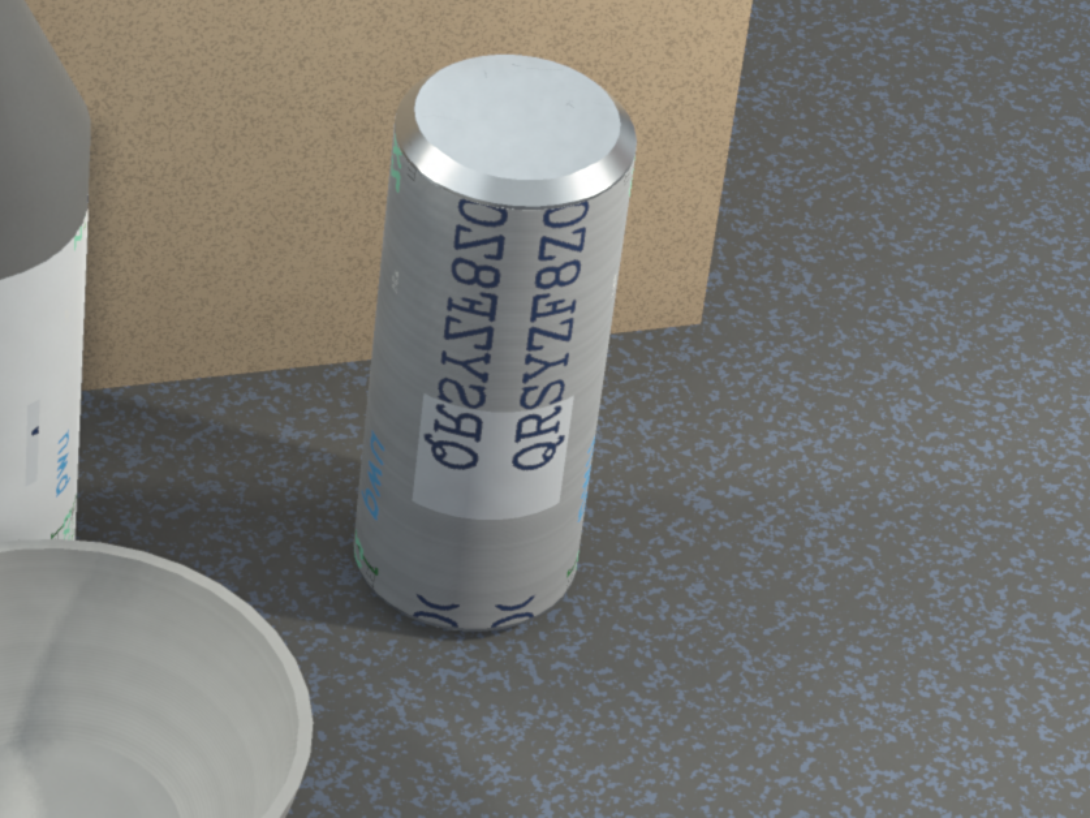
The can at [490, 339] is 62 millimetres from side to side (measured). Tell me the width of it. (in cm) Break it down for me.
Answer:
Real size ≈ 6.2 cm (given)
No estimate is needed, so the answer is 6.2 cm.
